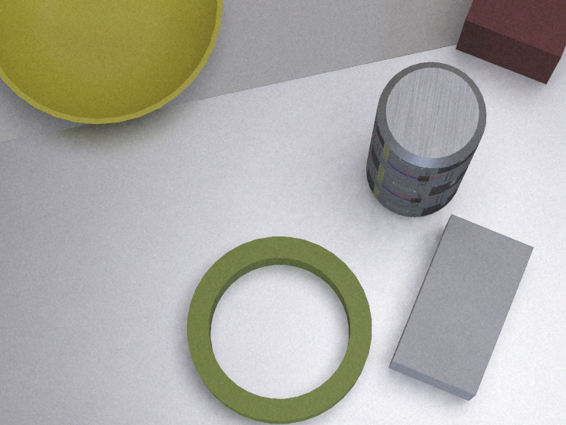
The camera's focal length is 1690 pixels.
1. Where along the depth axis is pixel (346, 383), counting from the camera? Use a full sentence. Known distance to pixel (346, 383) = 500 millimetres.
Measured from the camera, pixel (346, 383) is 500 millimetres away.
